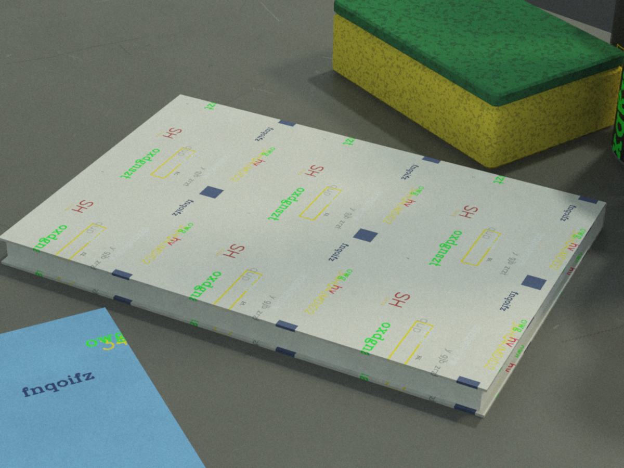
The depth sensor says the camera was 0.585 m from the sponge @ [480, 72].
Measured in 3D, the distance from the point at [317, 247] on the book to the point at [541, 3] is 2.422 m.
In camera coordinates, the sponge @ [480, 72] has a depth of 0.585 m.
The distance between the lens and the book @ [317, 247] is 0.518 m.
